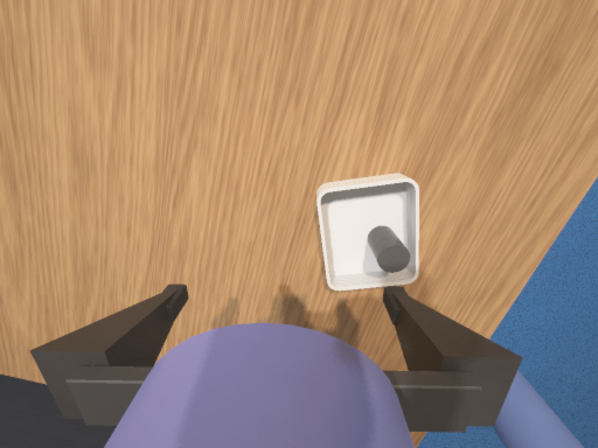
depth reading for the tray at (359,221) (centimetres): 26.4
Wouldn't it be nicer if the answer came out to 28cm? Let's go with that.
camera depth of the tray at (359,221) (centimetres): 26.4
